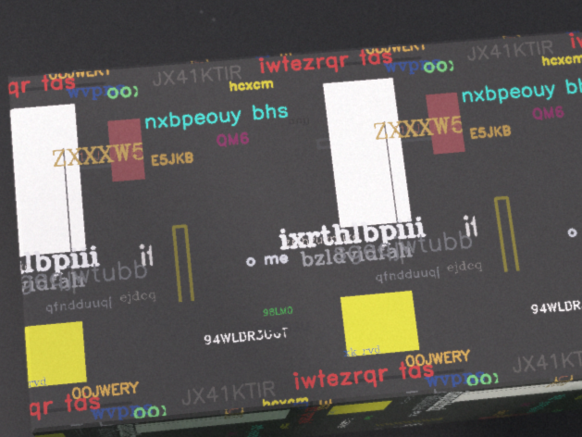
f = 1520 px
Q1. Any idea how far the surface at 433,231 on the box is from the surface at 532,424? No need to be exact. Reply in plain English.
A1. From the surface at 433,231 on the box to the surface at 532,424 it is 8 centimetres.

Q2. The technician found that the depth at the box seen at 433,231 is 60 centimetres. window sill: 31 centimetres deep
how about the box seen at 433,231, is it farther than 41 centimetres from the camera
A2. yep

